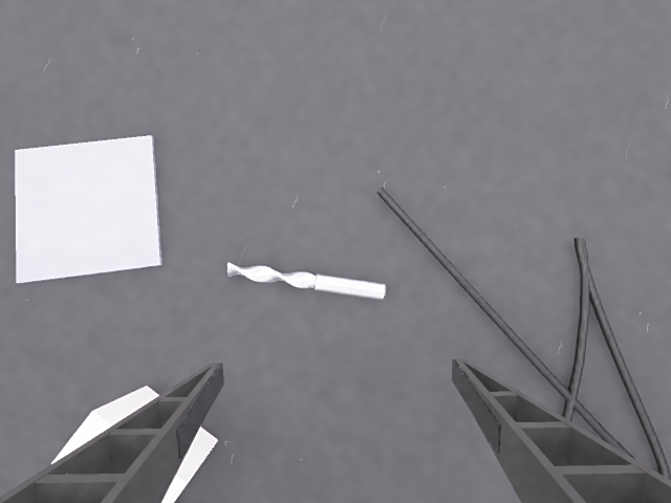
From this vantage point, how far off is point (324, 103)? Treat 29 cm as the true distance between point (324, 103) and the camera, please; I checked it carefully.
29 cm
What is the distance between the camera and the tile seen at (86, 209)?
26.7 cm
